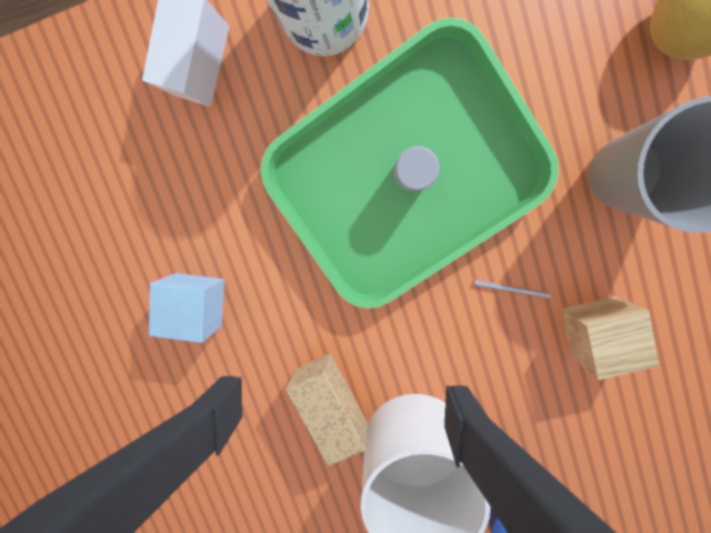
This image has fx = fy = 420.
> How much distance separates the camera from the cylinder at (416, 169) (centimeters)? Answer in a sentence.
The range from the camera to the cylinder at (416, 169) is 28.3 cm.
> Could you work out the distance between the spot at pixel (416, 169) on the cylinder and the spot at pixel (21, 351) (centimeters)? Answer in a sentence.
Between the spot at pixel (416, 169) on the cylinder and the spot at pixel (21, 351), the distance is 38 cm.
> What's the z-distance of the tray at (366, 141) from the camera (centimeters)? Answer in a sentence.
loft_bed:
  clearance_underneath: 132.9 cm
Seen from the camera, the tray at (366, 141) lies at a depth of 32.5 cm.
